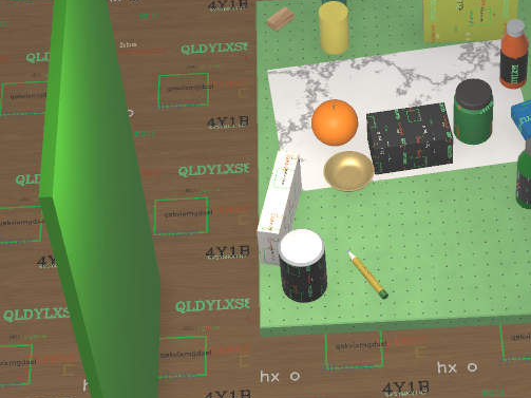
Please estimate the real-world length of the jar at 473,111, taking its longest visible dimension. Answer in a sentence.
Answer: The longest visible dimension of the jar at 473,111 is 0.12 m.
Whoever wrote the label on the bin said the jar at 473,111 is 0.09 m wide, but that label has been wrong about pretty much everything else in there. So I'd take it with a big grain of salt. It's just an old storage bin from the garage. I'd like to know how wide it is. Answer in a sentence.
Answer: The width across the jar at 473,111 works out to 0.06 m.
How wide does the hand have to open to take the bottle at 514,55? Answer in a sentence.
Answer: Measured across, the bottle at 514,55 comes to 0.05 m.
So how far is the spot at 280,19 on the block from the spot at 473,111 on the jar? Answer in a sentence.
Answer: The spot at 280,19 on the block and the spot at 473,111 on the jar are 0.45 m apart.
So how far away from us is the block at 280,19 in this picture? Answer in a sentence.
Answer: Measured from the camera, the block at 280,19 is 3.49 m away.
